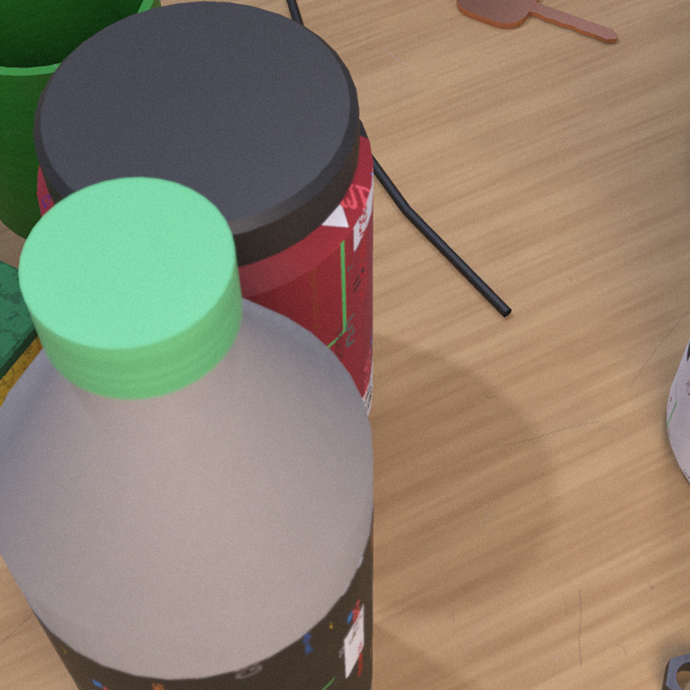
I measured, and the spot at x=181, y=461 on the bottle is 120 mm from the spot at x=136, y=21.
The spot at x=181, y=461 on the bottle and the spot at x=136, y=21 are 120 mm apart.
